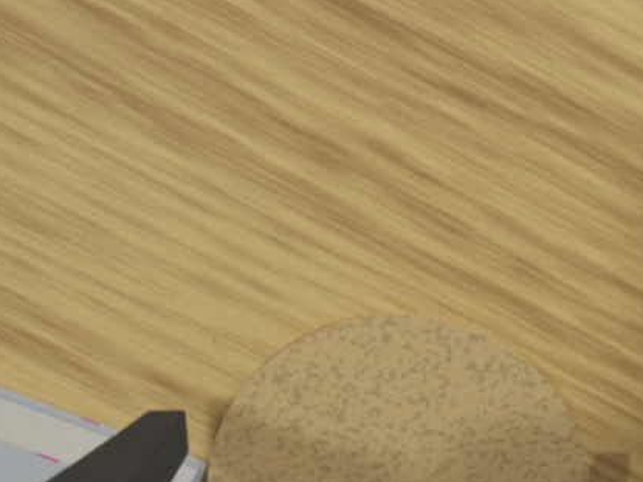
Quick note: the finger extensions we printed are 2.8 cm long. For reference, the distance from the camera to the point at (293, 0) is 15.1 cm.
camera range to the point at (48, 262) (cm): 16.6
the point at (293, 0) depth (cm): 15.1
